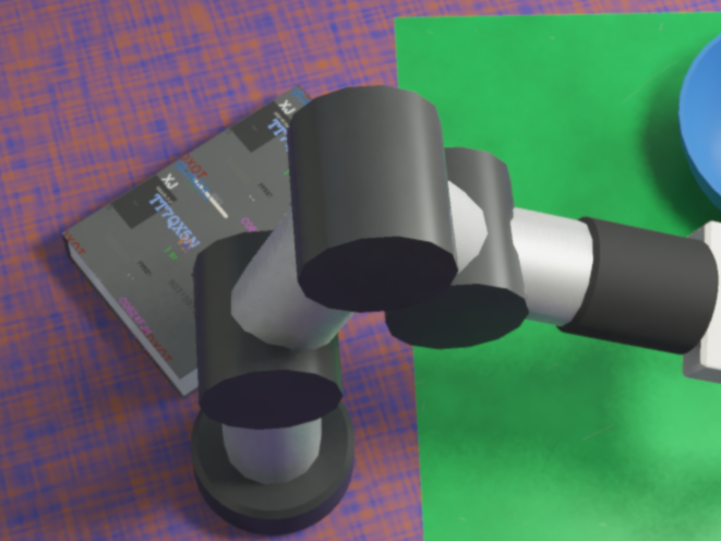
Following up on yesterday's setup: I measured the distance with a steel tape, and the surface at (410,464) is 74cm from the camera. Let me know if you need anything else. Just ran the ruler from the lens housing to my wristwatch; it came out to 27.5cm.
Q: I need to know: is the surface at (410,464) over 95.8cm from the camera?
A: nope
